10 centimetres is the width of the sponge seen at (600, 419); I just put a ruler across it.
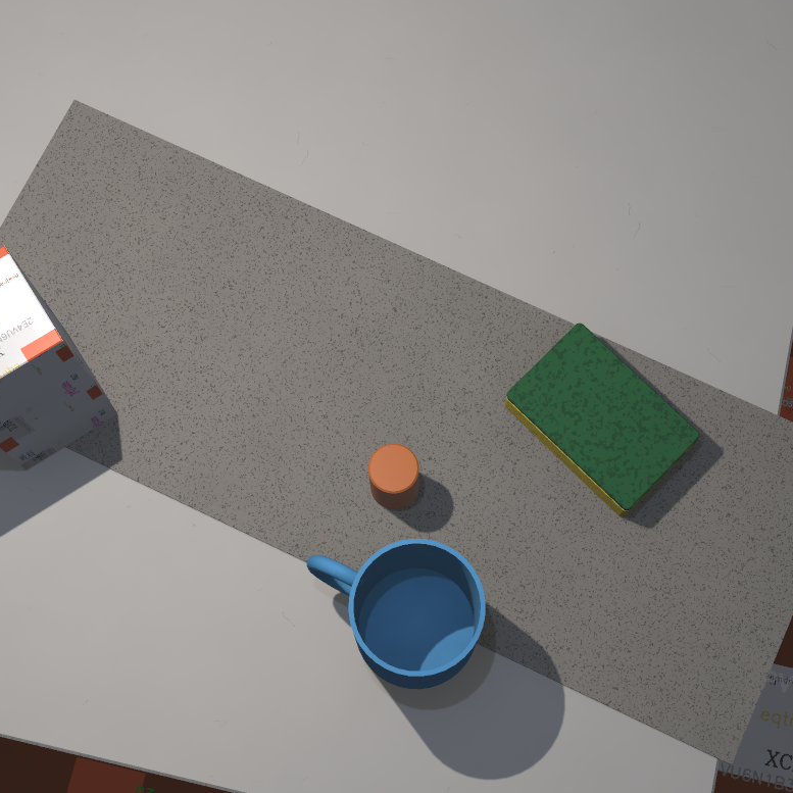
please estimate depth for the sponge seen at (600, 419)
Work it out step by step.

Physical span ≈ 10.0 cm (your figure)
Endpoints: (561, 459), (639, 377)
Span in pixels = √((639 − 561)² + (459 − 377)²) = 113 px
Focal length ≈ 1600 px
Distance from the camera = focal length × physical span ÷ span in pixels = 1600 × 10.0 ÷ 113 = 141.6 cm
